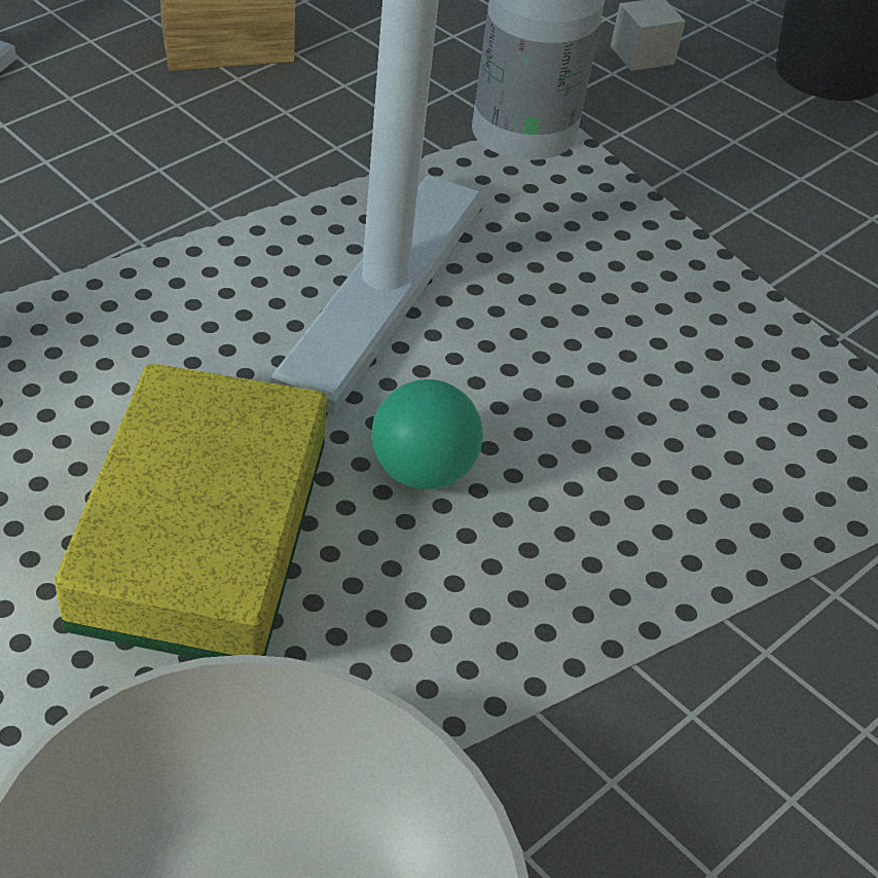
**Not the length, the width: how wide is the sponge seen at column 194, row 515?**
3 inches

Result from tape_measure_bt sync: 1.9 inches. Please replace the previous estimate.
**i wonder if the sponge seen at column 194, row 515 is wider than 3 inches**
no

